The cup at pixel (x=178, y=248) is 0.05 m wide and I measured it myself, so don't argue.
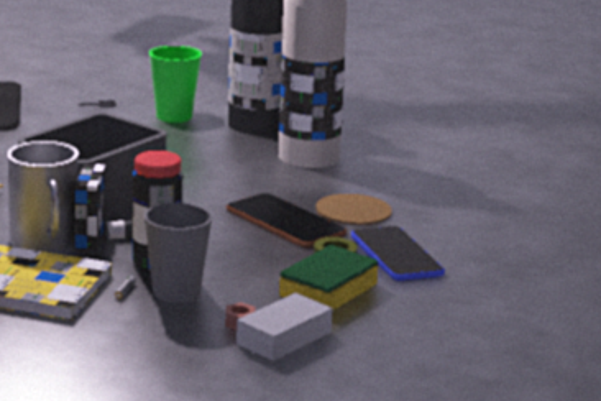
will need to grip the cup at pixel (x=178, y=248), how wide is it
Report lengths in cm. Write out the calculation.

Actual size: about 5.0 cm (from the question)
There's nothing to calculate: the width is 5.0 cm.
